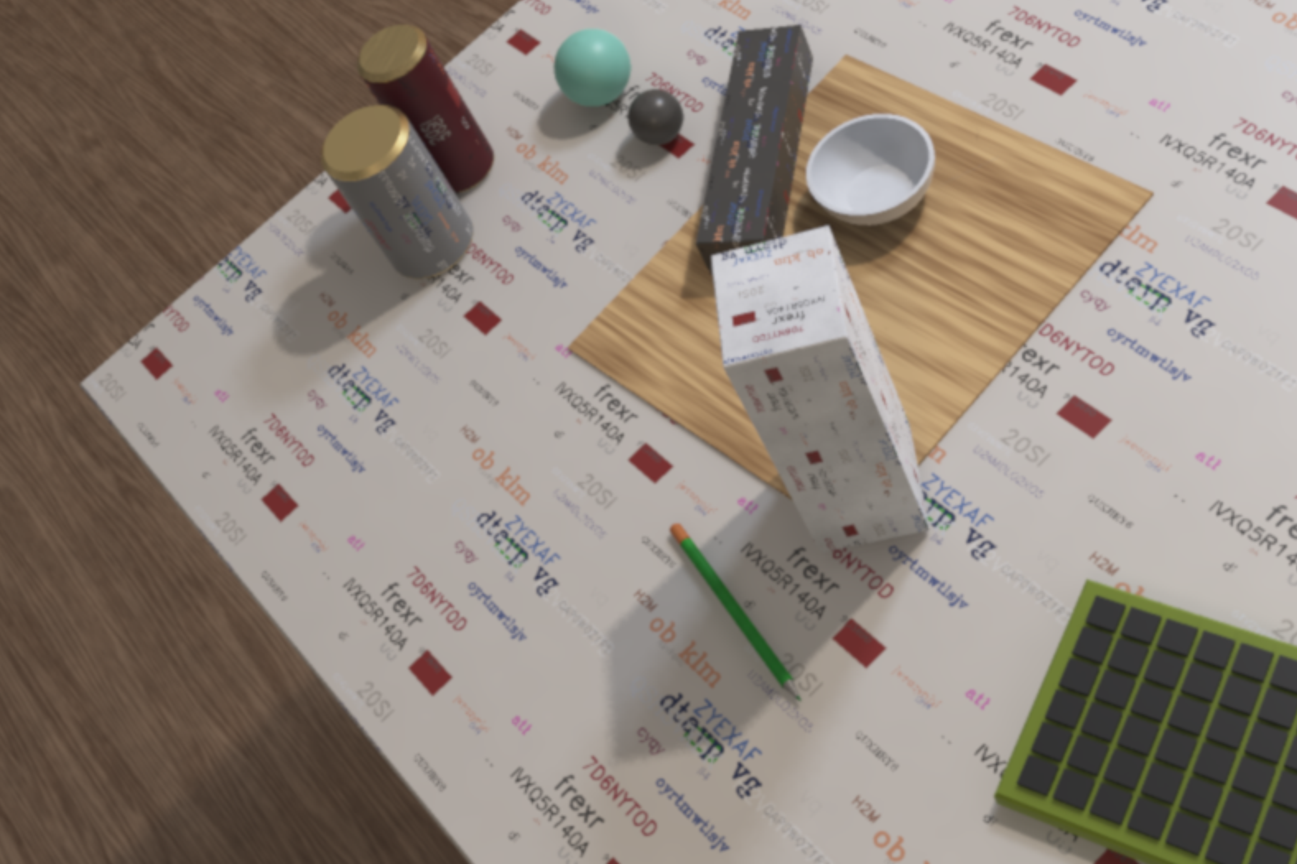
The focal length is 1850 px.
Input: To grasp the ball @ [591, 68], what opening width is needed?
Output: 5 centimeters.
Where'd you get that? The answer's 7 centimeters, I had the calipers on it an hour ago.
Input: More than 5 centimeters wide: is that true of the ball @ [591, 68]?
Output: Yes.
